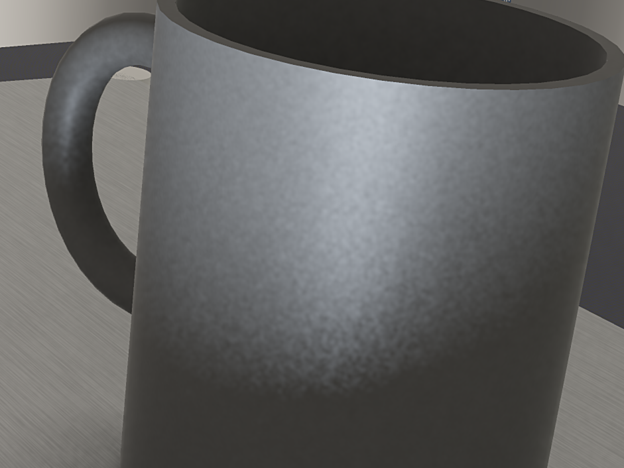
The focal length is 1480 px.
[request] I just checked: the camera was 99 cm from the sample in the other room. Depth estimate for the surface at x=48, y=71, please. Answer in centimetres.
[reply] About 540.2 cm.
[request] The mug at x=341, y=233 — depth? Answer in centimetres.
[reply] Roughly 21.6 cm.
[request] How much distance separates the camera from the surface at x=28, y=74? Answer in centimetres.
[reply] The surface at x=28, y=74 sits about 533 cm away.
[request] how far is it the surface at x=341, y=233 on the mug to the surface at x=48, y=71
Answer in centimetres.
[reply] About 530.9 cm, straight-line.
